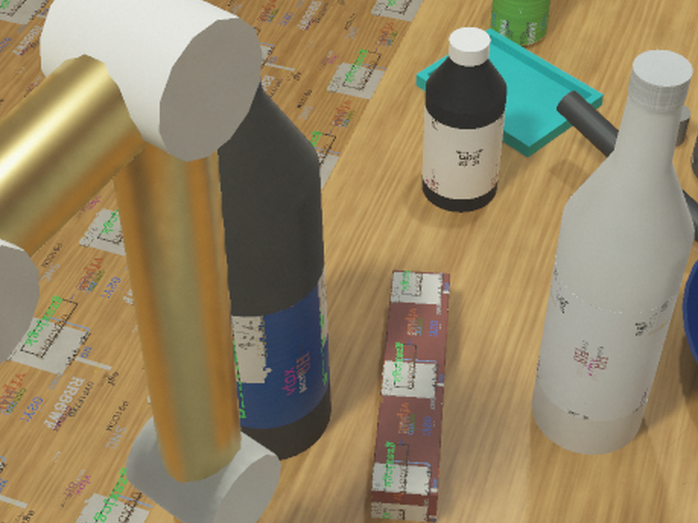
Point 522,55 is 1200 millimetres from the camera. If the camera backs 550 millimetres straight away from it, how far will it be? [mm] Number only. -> 1750
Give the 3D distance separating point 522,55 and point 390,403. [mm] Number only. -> 469
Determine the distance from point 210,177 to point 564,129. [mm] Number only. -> 689
